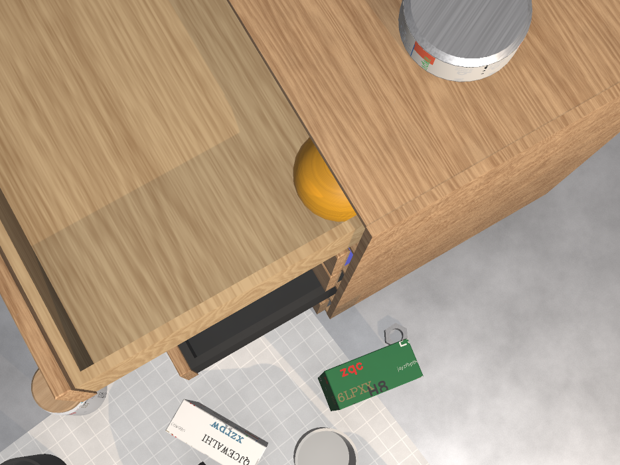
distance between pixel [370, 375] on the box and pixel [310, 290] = 123 millimetres
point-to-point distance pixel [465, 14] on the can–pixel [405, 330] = 553 millimetres
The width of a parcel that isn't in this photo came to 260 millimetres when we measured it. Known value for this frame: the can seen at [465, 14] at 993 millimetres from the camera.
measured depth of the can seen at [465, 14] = 993 millimetres
